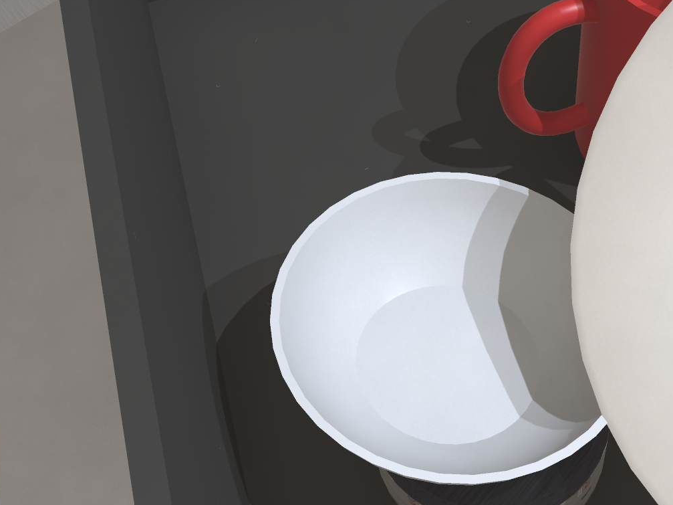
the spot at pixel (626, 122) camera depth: 39 centimetres
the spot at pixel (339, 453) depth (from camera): 46 centimetres
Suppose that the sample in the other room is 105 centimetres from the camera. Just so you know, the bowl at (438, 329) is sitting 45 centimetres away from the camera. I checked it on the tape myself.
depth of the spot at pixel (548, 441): 41 centimetres
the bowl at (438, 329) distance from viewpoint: 45 centimetres
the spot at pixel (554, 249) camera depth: 45 centimetres
